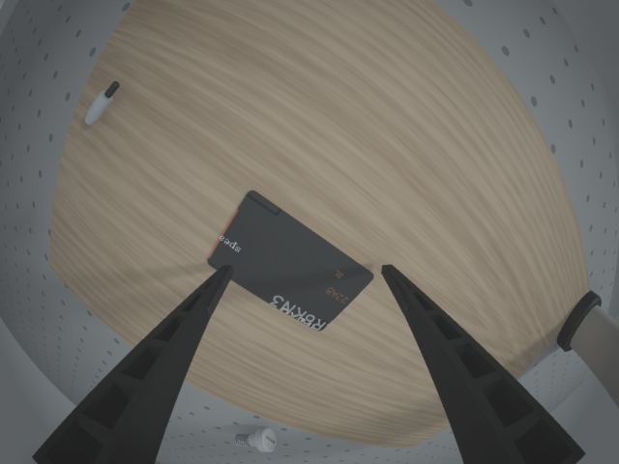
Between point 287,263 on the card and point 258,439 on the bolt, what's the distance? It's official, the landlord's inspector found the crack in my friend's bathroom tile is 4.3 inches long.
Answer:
About 8.4 inches, straight-line.
